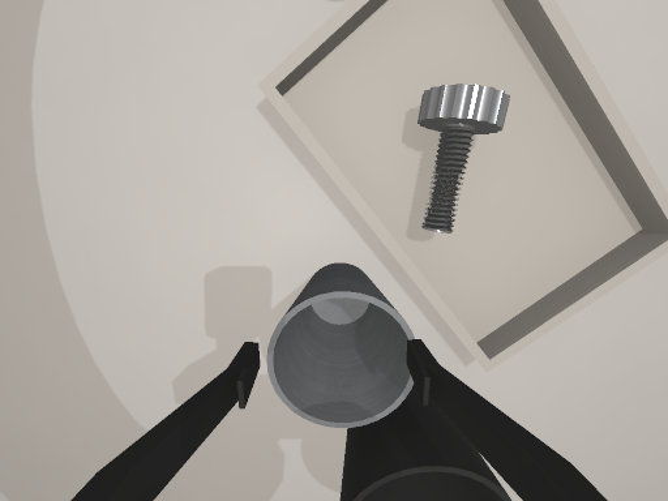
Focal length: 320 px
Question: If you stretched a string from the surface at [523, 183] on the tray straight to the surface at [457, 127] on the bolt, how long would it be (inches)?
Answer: 3 inches

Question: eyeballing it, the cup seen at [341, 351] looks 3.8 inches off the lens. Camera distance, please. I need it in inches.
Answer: 8.3 inches

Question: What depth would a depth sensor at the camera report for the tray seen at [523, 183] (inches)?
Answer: 8.6 inches

